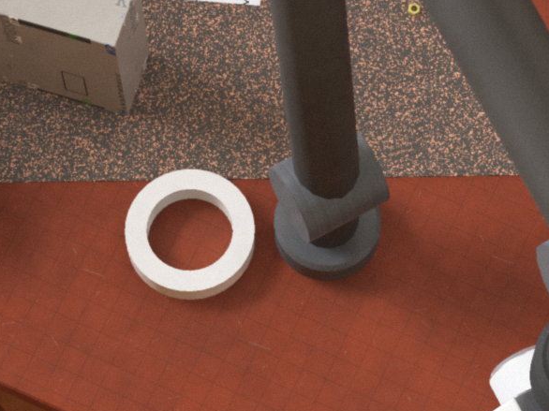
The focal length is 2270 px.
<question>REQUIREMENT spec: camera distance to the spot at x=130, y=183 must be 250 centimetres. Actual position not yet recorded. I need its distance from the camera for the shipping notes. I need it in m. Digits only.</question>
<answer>2.02</answer>
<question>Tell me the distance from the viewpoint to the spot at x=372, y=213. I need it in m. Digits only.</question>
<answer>1.97</answer>
